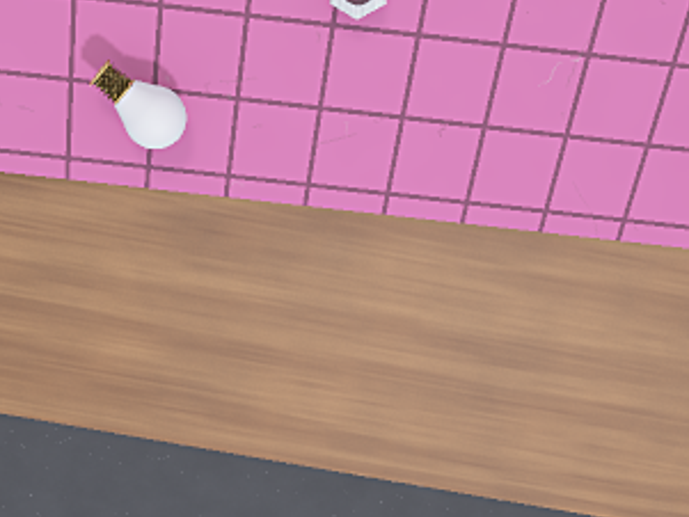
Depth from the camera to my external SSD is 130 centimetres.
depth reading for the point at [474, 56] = 37 centimetres
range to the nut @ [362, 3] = 35 centimetres
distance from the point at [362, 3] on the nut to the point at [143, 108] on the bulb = 9 centimetres
